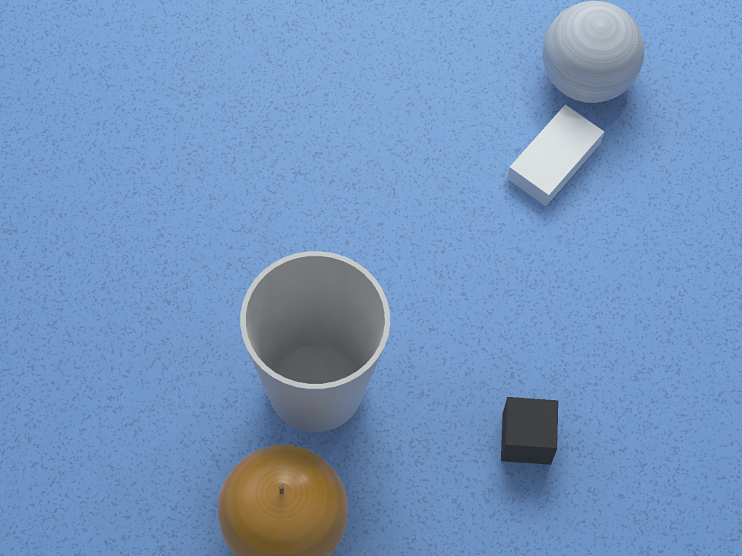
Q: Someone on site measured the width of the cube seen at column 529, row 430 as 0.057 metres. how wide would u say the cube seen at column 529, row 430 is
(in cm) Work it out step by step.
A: Real span = 5.7 cm (given)
Answer: 5.7 cm
